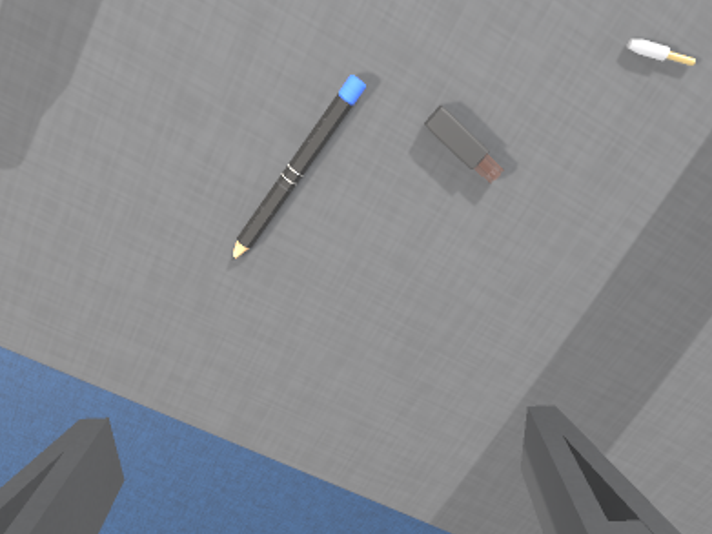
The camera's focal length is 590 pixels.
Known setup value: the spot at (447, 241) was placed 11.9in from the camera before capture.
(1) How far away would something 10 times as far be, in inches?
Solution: 119in
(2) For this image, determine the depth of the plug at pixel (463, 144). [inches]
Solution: 10.8in
